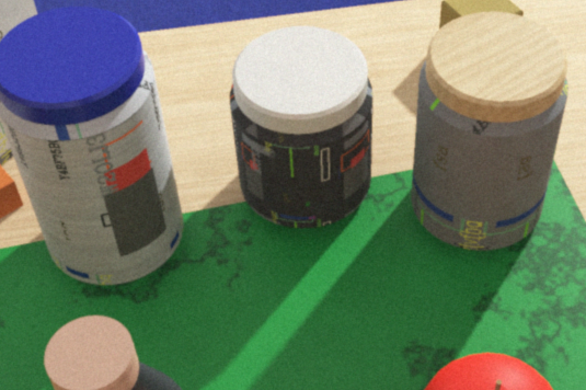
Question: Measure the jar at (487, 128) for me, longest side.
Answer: 5.3 inches

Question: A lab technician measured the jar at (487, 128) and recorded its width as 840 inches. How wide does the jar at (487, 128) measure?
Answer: That 840 inches doesn't fit this picture. I'd estimate 3 inches.

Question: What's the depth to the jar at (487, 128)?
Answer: 20.5 inches

